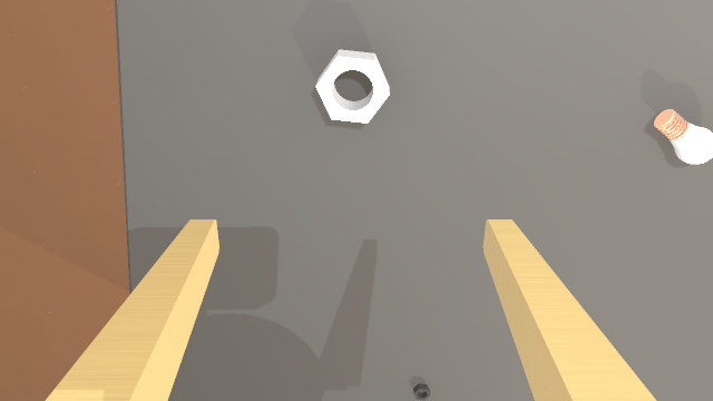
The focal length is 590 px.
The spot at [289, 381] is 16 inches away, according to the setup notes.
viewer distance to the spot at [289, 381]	16 inches.
